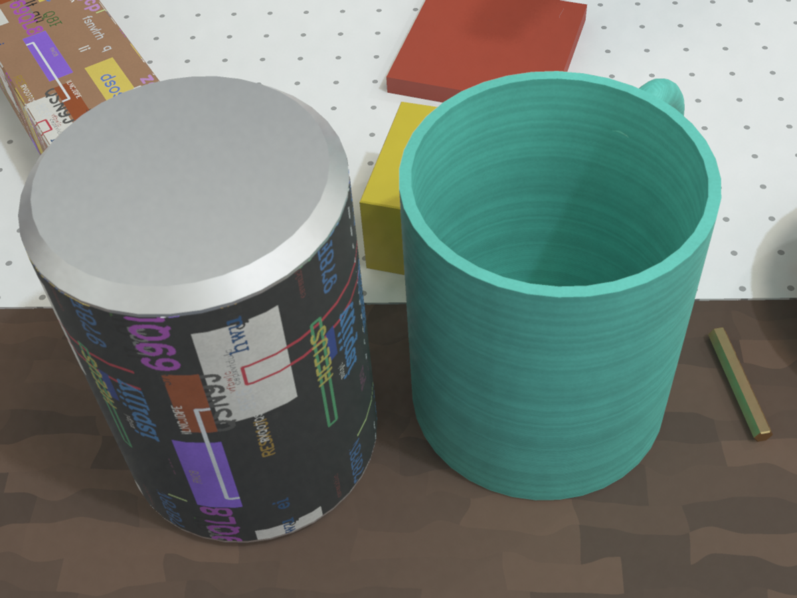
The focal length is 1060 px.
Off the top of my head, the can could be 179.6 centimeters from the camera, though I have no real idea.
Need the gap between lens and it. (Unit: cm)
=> 21.6 centimeters
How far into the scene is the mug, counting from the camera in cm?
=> 31.9 centimeters
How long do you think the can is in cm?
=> 12.5 centimeters
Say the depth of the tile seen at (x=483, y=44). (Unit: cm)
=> 42.1 centimeters
